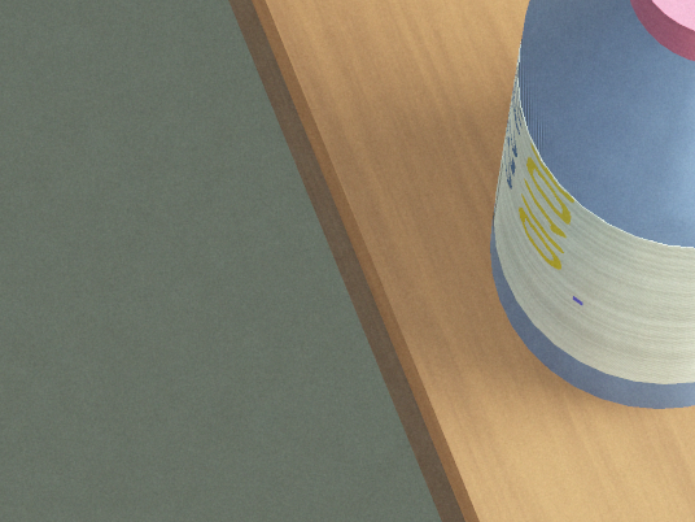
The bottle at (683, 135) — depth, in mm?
1089 millimeters.

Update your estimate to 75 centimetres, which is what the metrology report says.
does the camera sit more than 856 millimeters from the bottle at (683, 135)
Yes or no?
No.

